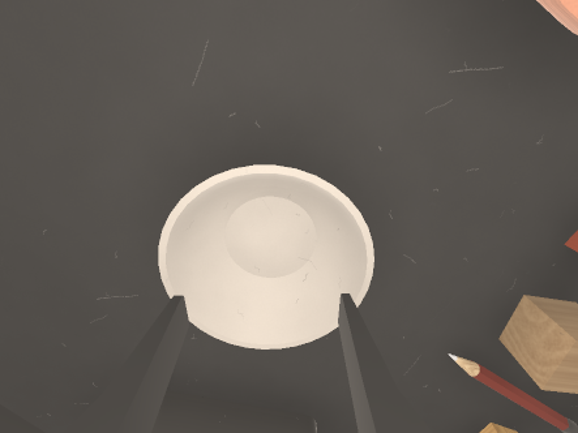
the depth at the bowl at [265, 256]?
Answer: 156 millimeters
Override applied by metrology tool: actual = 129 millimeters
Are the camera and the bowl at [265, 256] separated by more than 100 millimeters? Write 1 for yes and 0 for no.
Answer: 1
